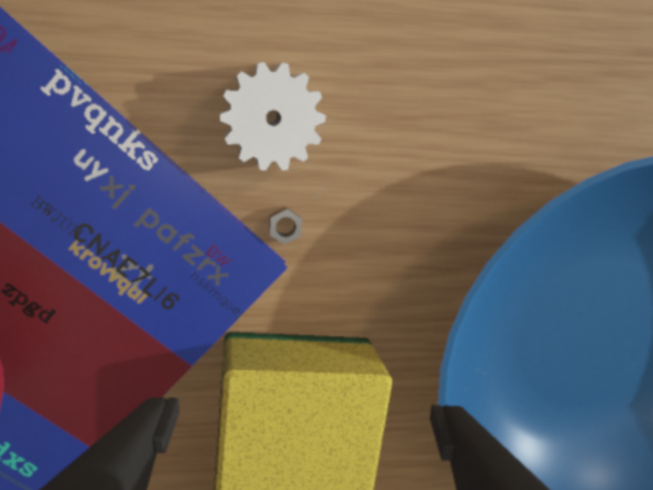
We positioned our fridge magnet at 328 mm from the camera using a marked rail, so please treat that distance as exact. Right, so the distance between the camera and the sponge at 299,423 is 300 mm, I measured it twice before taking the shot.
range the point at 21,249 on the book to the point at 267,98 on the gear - 148 mm
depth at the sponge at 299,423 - 300 mm
